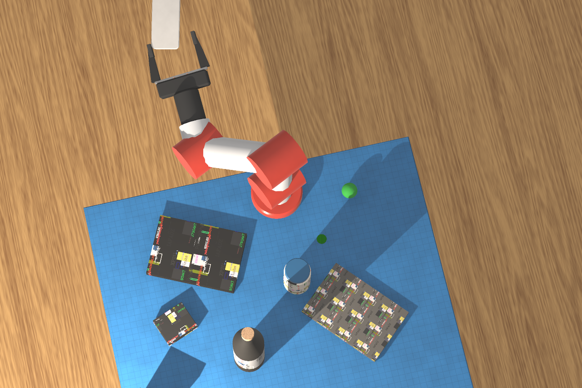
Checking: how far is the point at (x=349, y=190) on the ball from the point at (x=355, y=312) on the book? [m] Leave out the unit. 0.31
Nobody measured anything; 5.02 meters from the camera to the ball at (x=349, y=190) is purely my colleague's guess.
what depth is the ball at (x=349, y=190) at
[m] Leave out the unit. 4.78
